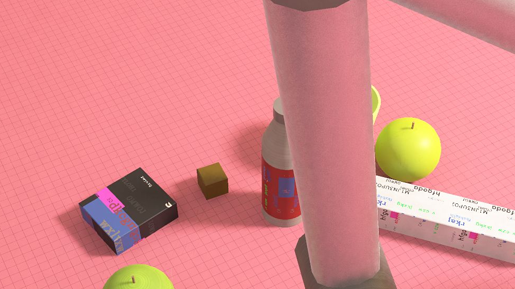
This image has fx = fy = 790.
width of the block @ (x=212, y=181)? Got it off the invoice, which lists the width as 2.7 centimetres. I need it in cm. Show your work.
Actual size ≈ 2.7 cm (from the question)
So the width is 2.7 cm.
